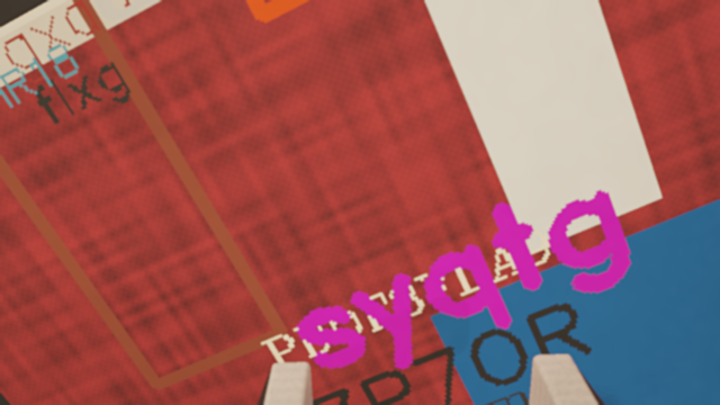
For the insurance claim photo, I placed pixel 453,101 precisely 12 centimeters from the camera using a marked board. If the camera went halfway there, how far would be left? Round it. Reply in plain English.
That would be 6 centimeters.

